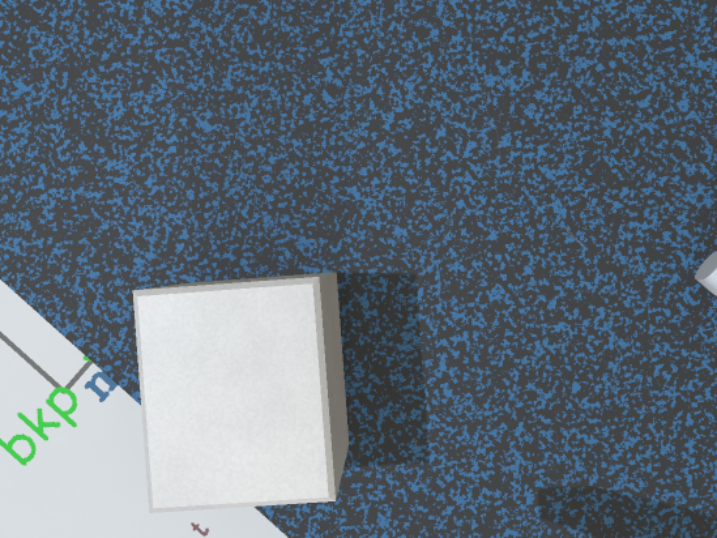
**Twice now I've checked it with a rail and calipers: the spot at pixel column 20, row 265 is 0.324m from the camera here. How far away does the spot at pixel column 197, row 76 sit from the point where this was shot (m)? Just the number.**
0.32

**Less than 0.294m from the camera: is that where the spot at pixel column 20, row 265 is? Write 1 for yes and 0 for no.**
0

